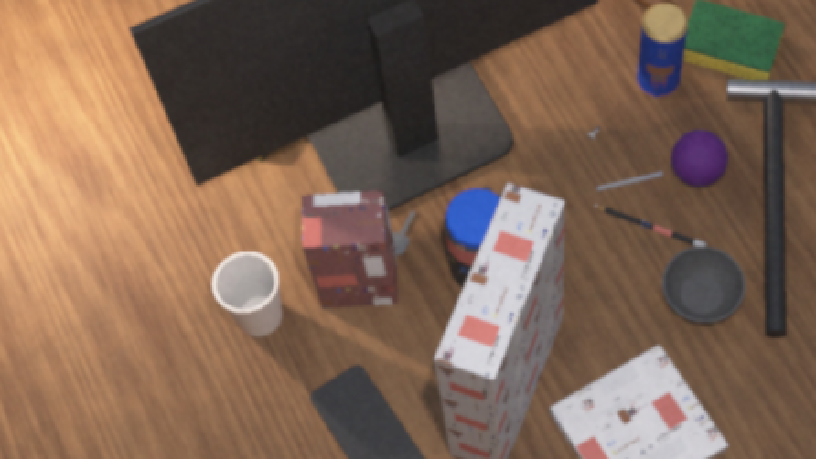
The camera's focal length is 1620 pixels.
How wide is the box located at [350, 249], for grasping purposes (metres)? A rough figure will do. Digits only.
0.1
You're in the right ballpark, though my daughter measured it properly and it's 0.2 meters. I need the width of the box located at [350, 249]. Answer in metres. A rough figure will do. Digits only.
0.2
